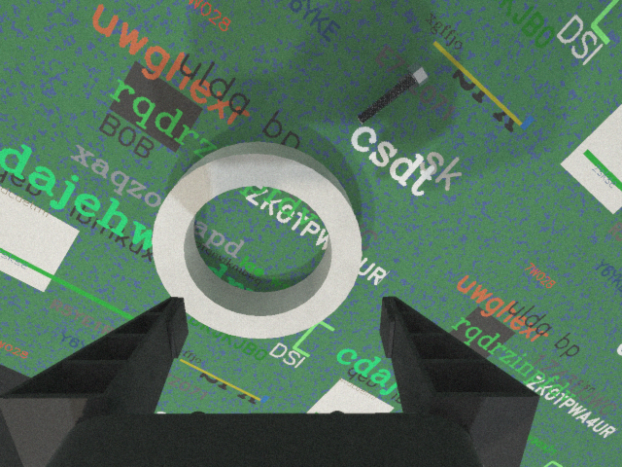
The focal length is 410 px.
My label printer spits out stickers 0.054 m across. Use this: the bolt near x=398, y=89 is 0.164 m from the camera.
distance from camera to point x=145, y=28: 0.156 m
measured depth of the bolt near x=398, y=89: 0.164 m
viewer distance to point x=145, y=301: 0.208 m
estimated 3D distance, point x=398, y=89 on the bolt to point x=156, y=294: 0.148 m
